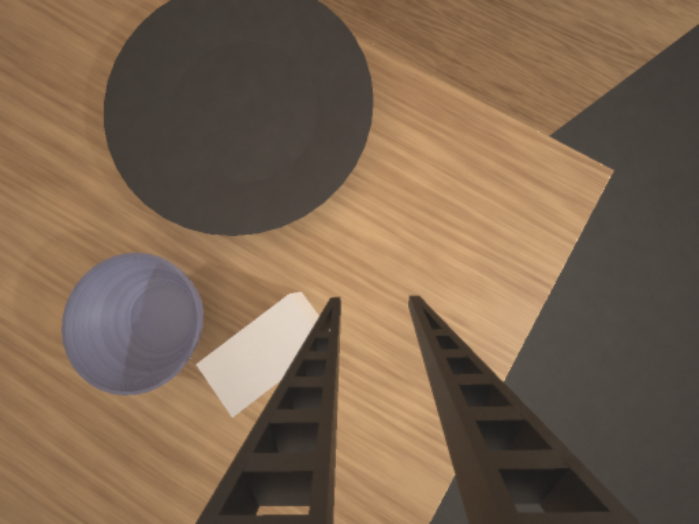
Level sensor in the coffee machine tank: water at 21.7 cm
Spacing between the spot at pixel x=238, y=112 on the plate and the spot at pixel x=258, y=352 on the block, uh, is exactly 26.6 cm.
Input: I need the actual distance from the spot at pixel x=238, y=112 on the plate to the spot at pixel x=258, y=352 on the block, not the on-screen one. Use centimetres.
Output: 26.6 centimetres
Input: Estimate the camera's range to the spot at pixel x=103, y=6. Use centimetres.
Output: approximately 30.7 centimetres
